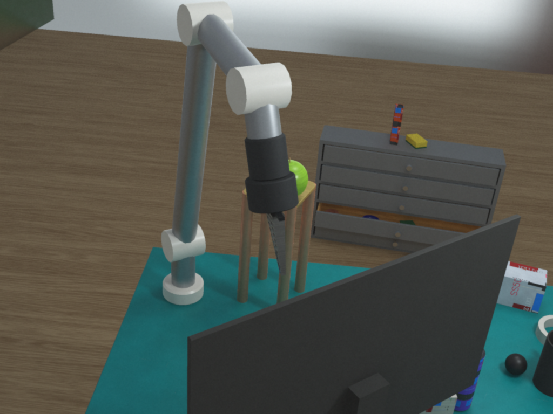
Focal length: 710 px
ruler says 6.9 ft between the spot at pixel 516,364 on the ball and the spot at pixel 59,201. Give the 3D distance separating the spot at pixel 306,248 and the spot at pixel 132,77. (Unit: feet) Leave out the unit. 9.9
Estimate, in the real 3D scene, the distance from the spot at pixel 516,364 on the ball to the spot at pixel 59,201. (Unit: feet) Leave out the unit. 6.9
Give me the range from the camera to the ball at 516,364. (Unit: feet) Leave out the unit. 3.6
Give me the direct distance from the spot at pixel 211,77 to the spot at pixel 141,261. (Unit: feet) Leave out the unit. 5.3
